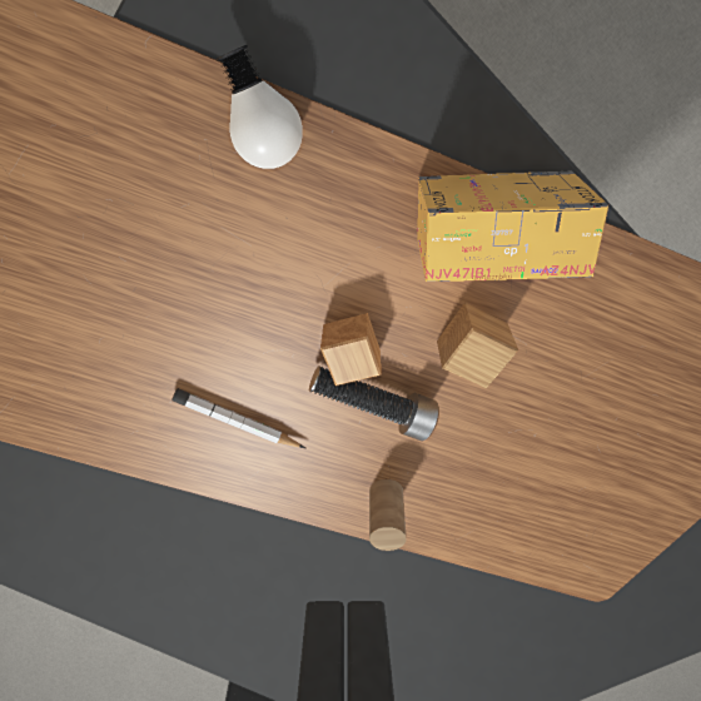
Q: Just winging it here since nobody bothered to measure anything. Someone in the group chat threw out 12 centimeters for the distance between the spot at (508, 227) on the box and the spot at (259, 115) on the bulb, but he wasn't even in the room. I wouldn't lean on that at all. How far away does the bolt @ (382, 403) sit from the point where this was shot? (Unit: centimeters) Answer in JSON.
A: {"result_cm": 37.9}
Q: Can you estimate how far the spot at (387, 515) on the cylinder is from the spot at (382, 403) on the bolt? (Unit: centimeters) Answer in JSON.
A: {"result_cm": 9.8}
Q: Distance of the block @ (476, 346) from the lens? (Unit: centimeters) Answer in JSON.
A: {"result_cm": 33.6}
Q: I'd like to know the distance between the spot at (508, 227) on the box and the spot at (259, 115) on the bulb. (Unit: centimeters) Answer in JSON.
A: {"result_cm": 13.2}
